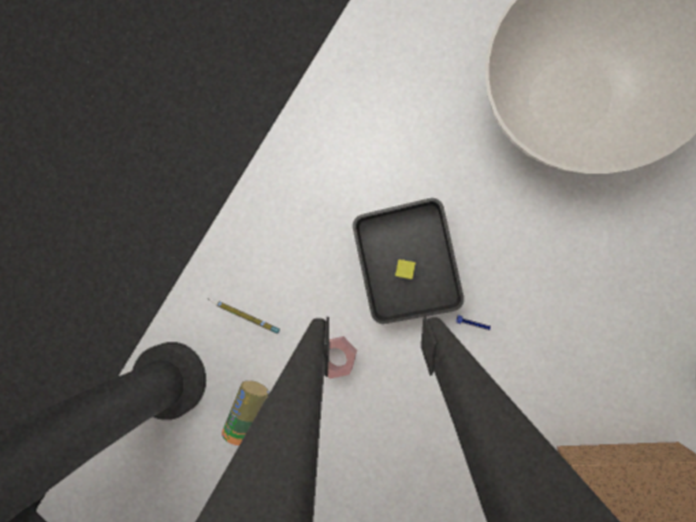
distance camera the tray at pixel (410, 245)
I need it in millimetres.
approximately 393 mm

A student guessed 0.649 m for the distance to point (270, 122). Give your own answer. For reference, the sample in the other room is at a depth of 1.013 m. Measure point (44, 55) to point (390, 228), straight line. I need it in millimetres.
approximately 1649 mm

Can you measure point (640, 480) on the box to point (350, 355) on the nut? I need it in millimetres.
approximately 283 mm

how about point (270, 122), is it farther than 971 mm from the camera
yes

